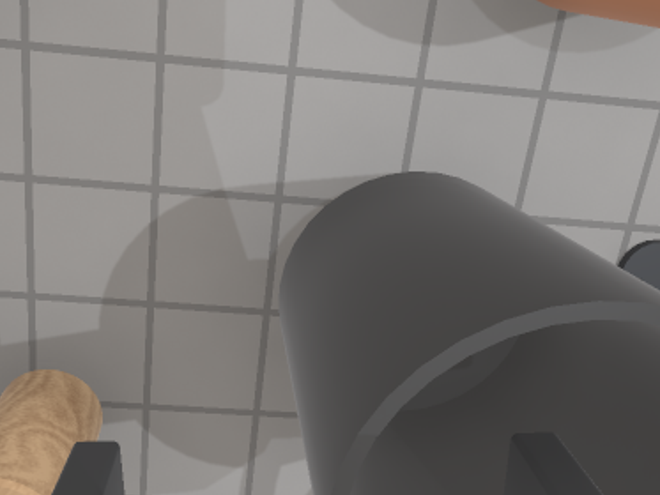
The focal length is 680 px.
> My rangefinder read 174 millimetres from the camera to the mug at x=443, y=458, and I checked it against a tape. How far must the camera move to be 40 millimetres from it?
Going by the figure you gave, it's 134 millimetres.
